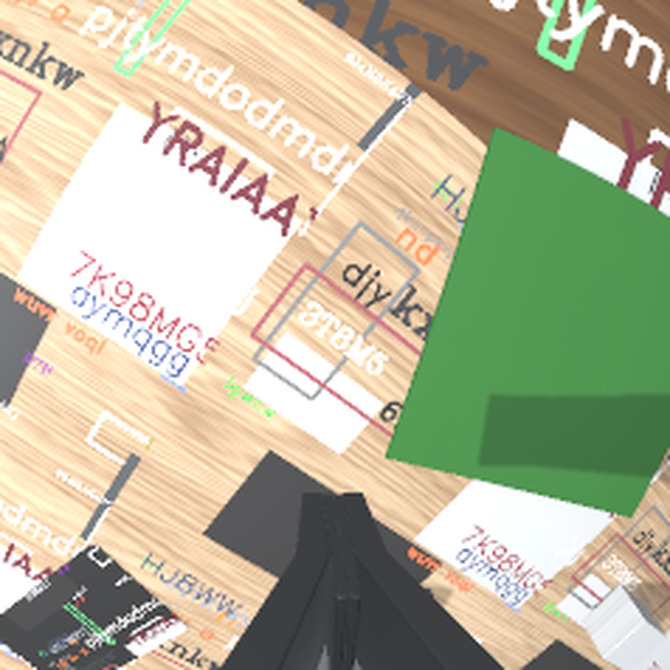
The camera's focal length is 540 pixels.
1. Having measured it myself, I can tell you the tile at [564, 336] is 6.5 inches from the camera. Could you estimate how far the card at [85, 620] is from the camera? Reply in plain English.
That's 7.1 inches.
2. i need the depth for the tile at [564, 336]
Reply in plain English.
No need to estimate: it's 6.5 inches.
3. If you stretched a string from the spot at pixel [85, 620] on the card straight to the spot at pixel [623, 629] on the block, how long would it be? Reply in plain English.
I get 8.9 inches.
